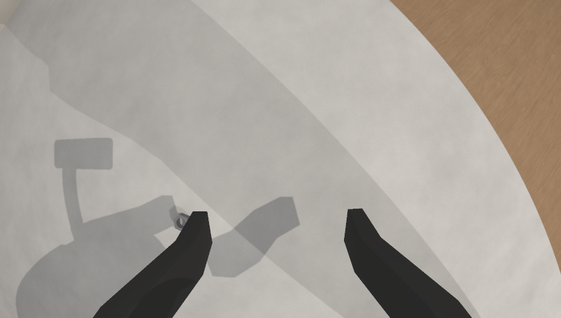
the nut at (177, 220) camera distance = 8.5 inches.
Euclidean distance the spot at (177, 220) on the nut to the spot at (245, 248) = 2.4 inches.
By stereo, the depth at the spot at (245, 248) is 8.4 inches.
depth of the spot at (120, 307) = 3.3 inches.
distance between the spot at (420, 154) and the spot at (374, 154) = 1.5 inches.
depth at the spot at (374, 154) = 8.1 inches.
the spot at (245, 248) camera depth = 8.4 inches.
